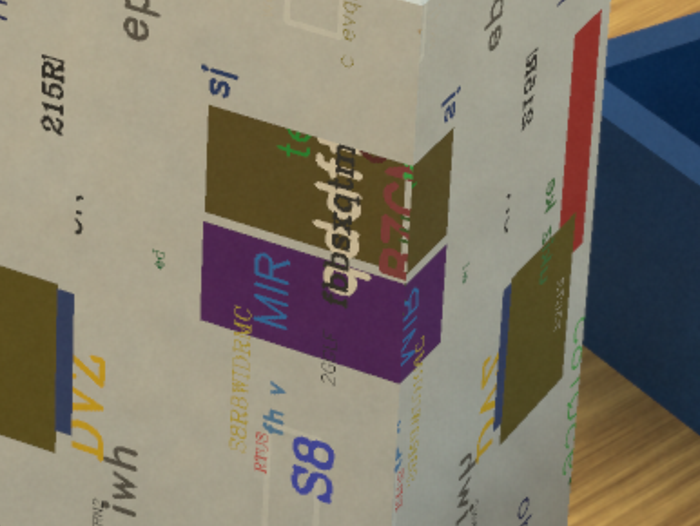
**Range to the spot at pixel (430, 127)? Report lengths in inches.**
25.4 inches.

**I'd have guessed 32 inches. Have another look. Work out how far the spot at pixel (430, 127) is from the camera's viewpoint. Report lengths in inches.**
25.4 inches.

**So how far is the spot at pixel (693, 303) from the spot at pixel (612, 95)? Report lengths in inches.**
1.6 inches.

